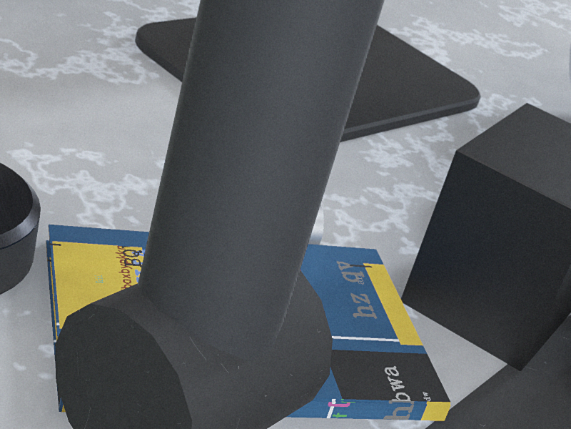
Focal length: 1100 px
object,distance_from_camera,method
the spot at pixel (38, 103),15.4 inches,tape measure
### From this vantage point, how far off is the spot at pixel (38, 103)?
15.4 inches

